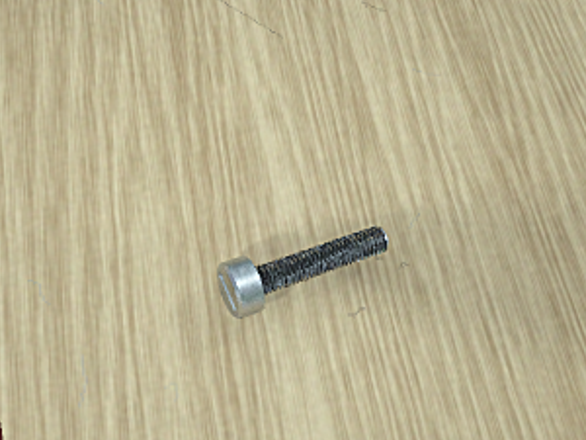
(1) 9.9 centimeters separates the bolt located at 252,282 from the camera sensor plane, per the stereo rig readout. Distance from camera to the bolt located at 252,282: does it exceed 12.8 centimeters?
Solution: No
